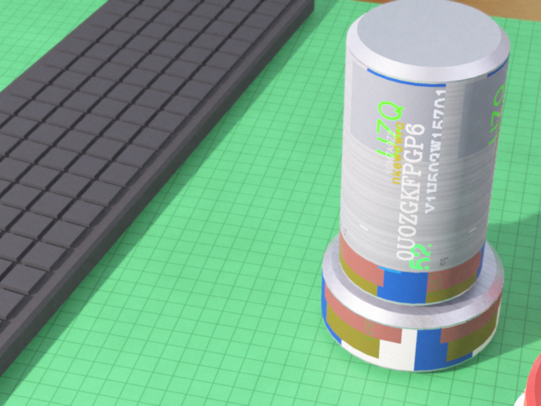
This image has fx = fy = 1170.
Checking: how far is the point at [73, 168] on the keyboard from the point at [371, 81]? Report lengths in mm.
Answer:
235
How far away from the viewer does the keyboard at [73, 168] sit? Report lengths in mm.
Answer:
641
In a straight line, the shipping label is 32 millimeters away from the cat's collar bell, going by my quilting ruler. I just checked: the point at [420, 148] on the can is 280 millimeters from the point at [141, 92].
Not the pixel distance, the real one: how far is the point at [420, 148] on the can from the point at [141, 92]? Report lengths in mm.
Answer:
280
